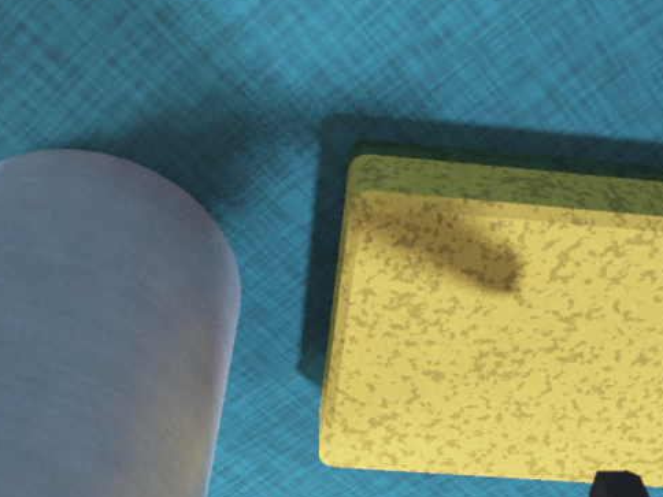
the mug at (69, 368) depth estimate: 104 mm
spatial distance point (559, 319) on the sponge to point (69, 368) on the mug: 87 mm
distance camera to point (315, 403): 187 mm
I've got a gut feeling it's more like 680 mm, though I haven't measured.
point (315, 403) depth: 187 mm
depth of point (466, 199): 131 mm
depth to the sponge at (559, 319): 142 mm
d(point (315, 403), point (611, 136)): 93 mm
